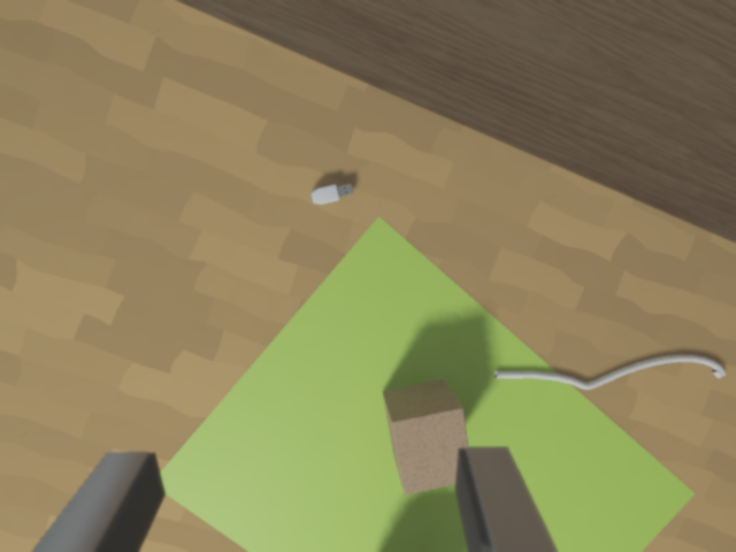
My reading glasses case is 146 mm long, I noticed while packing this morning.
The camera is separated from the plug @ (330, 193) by 377 mm.
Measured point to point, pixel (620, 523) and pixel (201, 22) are 575 mm apart.
